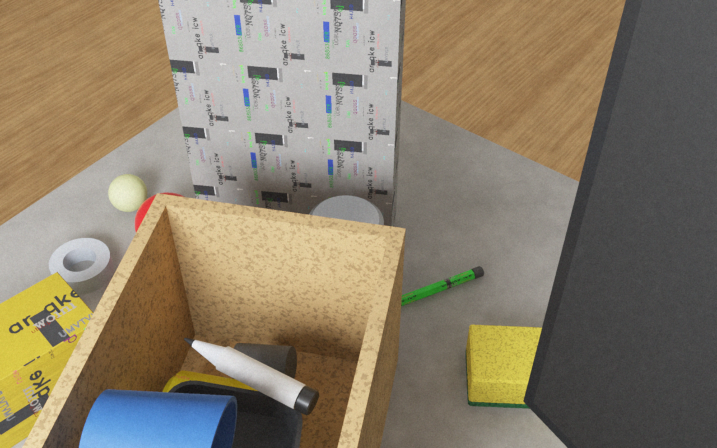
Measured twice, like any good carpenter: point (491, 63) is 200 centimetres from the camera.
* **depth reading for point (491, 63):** 200 centimetres.
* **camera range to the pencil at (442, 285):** 62.7 centimetres.
